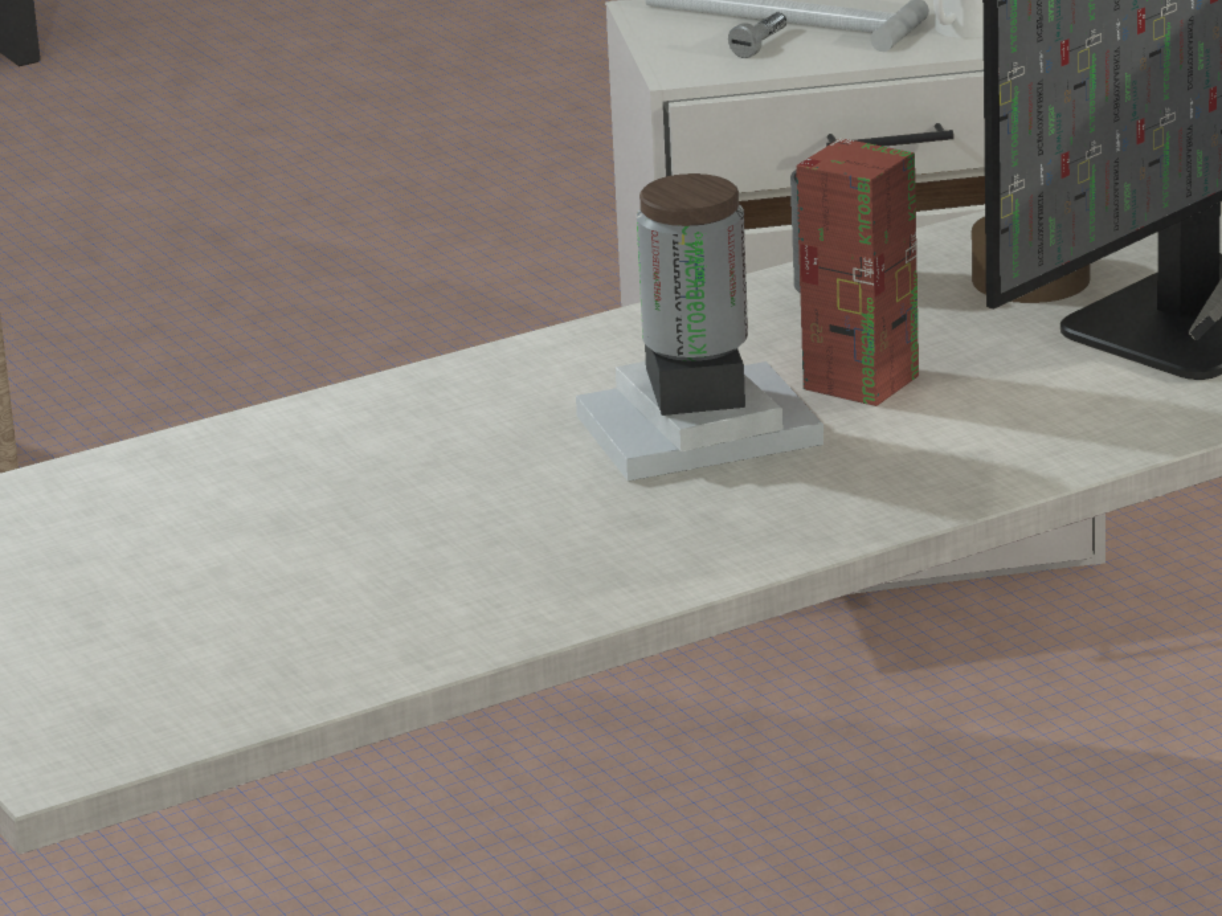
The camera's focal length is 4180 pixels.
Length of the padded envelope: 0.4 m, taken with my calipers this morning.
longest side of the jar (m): 0.15
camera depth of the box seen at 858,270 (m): 3.44
